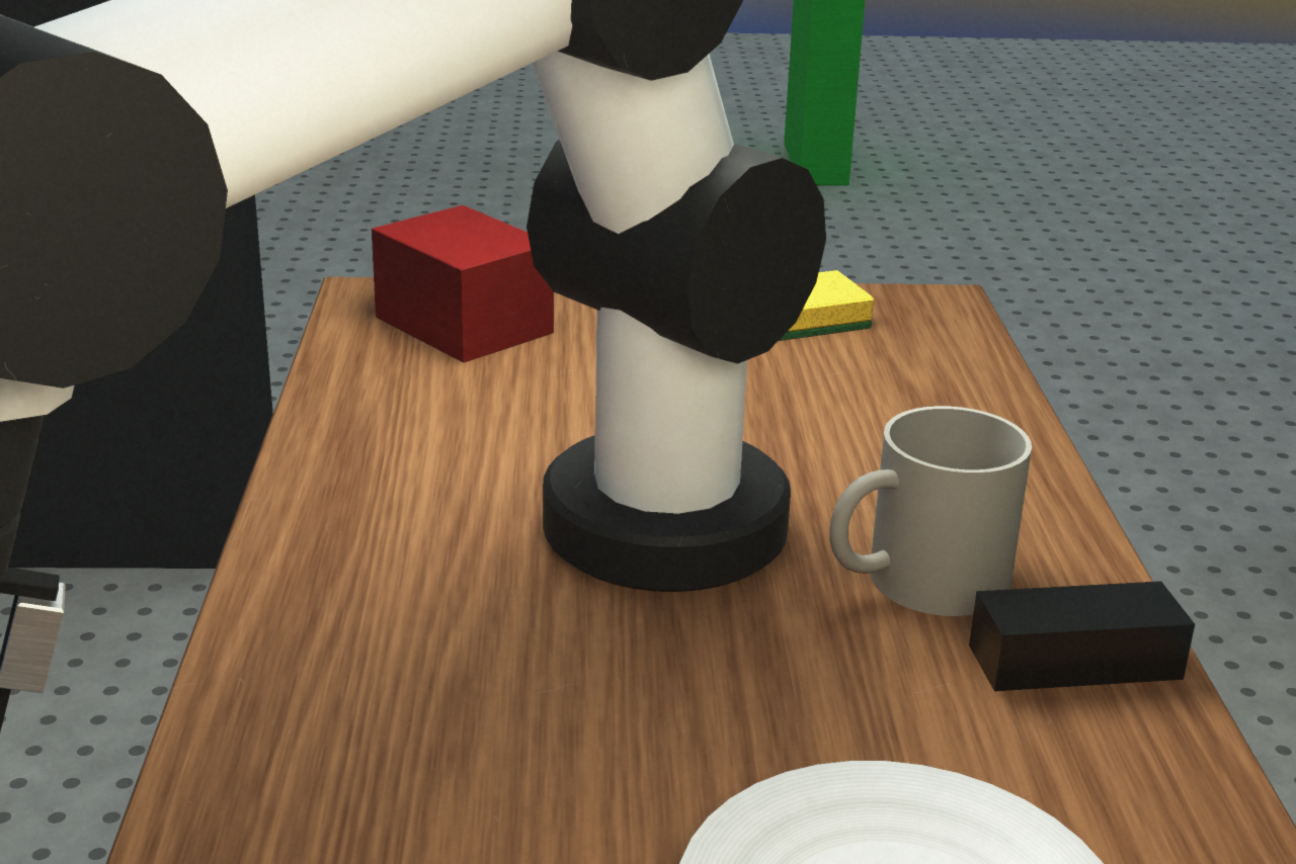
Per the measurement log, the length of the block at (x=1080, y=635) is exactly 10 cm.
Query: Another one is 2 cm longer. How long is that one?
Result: Going by the figure you gave, it's 12 cm.
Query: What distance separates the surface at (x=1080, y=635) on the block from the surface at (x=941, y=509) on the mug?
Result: I get 8.7 cm.
